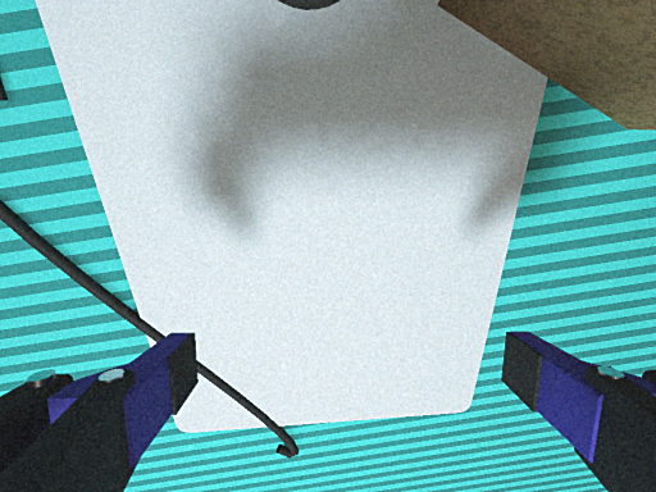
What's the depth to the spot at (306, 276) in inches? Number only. 6.3
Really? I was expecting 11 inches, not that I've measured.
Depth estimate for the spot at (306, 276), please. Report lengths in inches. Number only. 6.3
